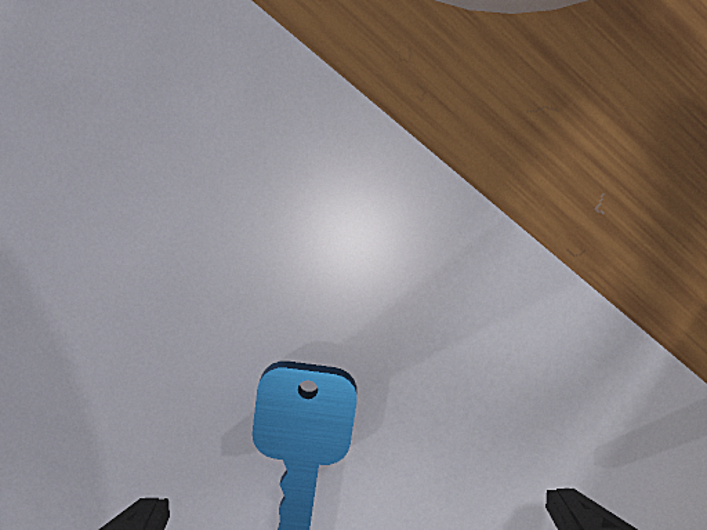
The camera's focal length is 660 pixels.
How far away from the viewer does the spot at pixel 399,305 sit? 129 mm or so.
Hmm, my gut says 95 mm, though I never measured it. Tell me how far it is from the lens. Its depth is about 129 mm.
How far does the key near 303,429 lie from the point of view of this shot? Its depth is about 131 mm.
